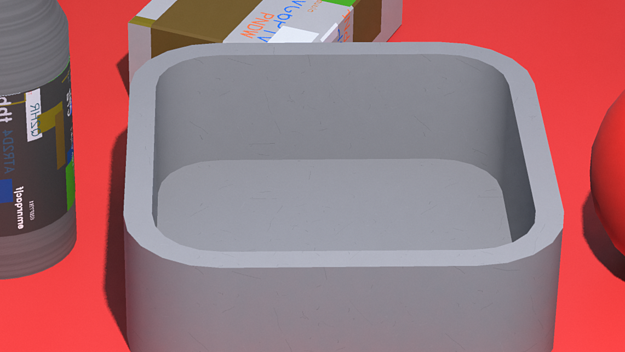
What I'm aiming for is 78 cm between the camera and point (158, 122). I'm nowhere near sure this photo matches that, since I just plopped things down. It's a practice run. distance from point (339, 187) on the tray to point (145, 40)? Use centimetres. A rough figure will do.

9 cm

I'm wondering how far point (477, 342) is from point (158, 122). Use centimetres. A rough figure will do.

13 cm

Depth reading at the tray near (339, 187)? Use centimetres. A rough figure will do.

77 cm

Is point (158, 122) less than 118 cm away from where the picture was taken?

Yes

